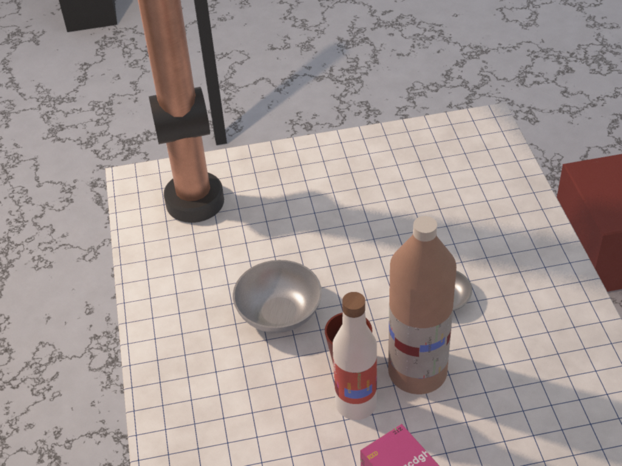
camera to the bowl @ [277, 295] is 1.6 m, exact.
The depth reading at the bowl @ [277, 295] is 1.6 m.
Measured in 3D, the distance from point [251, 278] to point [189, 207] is 0.2 m.
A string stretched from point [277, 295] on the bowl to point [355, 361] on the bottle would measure 0.3 m.
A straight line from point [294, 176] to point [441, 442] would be 0.6 m long.
